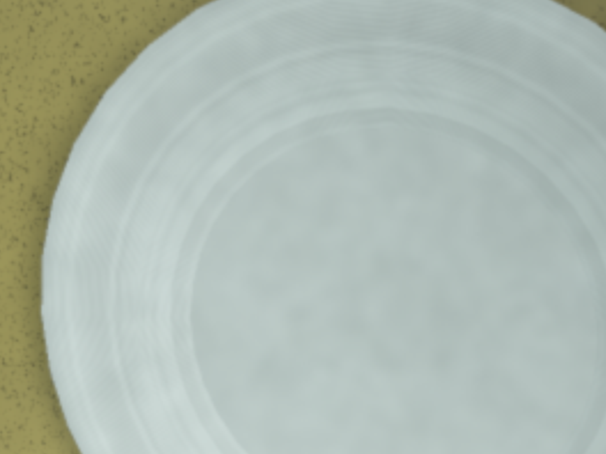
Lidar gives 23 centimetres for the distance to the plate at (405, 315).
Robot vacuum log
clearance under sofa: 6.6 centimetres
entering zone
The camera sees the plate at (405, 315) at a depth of 23 centimetres.
